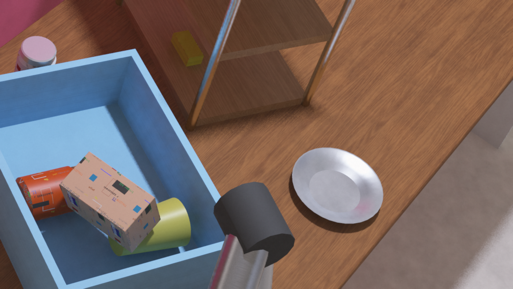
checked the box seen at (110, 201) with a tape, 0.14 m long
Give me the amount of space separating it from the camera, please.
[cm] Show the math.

Actual size ≈ 14.0 cm (from the question)
Edge pixels: (70, 172), (150, 230)
Size in the image = √((150 - 70)² + (230 - 172)²) = 99 px
Focal length ≈ 1380 px
Depth = focal length · actual size / size in the image = 1380 · 14.0 / 99 = 195.2 cm
